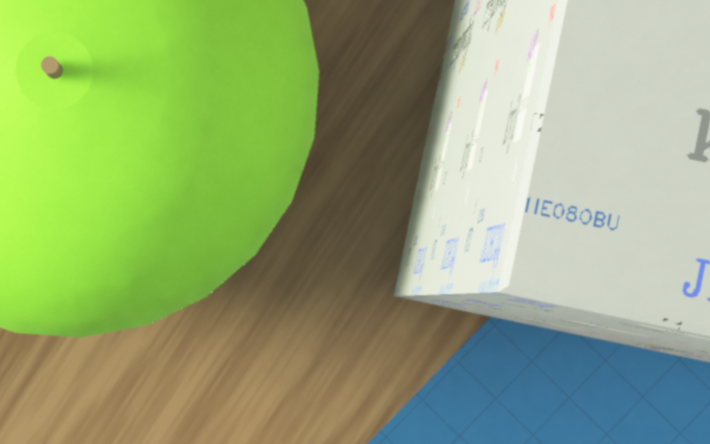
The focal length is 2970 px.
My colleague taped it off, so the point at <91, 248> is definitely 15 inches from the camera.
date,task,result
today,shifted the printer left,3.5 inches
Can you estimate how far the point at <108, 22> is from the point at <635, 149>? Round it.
I get 5 inches.

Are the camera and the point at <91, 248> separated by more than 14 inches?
Yep

